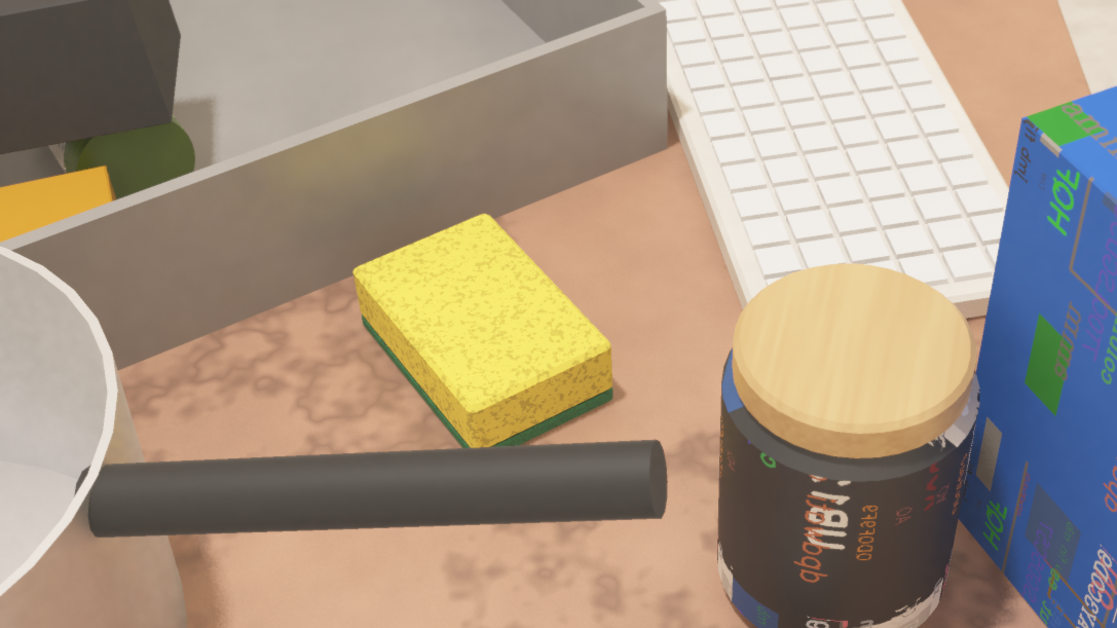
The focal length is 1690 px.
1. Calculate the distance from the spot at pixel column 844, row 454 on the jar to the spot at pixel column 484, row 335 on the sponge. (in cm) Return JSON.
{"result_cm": 19.2}
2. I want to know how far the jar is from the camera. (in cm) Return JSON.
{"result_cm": 51}
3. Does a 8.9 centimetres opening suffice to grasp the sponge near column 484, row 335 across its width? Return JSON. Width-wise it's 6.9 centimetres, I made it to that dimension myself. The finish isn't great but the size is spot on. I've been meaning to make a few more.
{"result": true}
